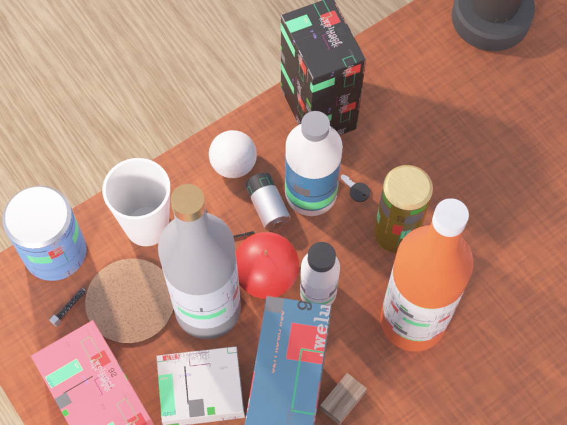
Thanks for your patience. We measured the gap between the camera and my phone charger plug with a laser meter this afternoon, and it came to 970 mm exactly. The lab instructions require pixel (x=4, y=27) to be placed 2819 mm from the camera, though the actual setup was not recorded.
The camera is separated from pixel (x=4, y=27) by 2256 mm.
